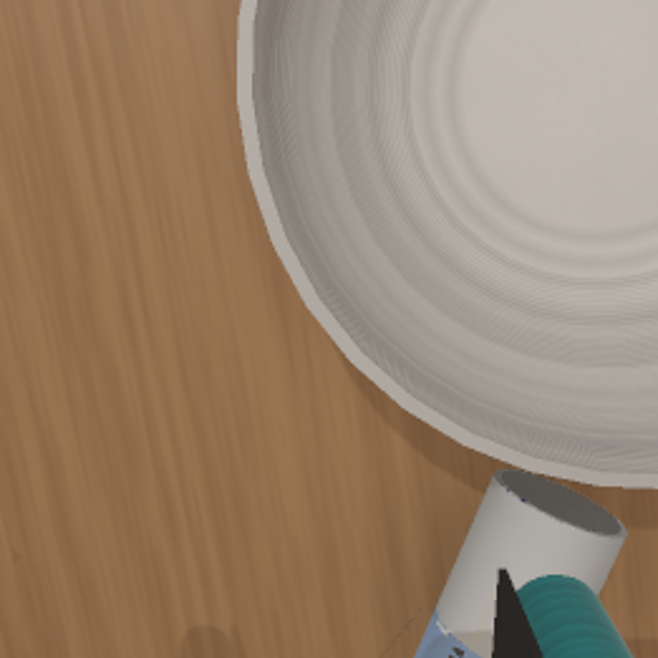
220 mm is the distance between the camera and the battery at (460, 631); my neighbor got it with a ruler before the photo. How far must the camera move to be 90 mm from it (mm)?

That comes to 130 mm.

